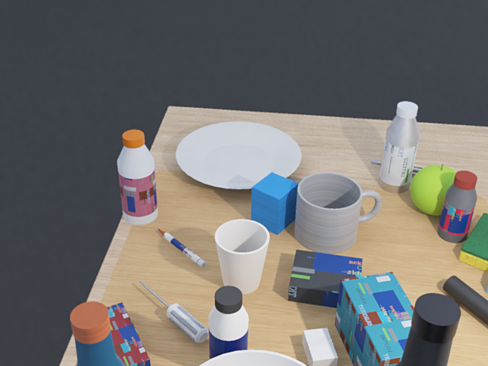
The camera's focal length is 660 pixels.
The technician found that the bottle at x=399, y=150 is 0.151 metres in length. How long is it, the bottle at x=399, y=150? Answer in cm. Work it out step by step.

Actual size = 15.1 cm, as given
No estimate is needed, so the answer is 15.1 cm.
